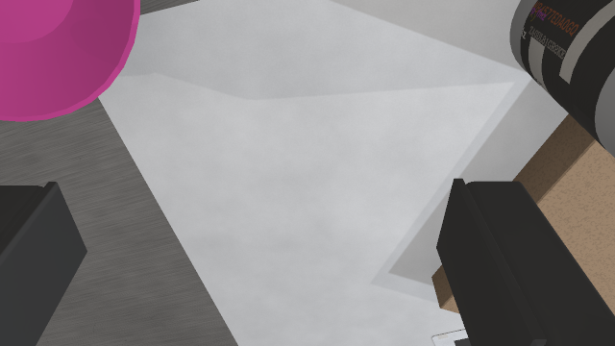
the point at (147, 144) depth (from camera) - 10.9 inches
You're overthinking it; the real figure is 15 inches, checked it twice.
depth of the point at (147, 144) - 15 inches
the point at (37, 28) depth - 12.5 inches
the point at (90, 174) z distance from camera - 15.9 inches
